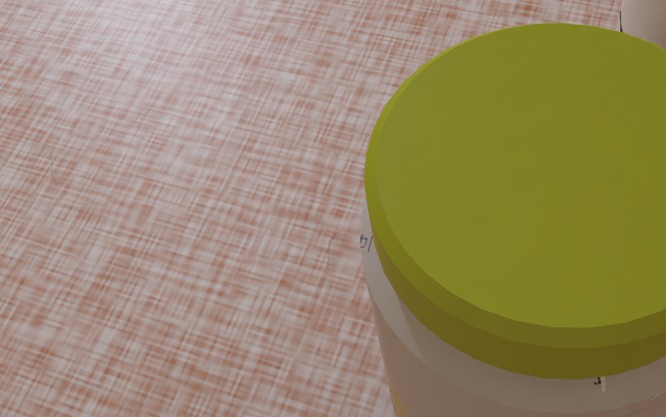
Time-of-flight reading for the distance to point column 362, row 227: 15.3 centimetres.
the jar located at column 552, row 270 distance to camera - 12.3 centimetres
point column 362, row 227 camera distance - 15.3 centimetres
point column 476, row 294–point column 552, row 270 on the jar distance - 1.1 centimetres
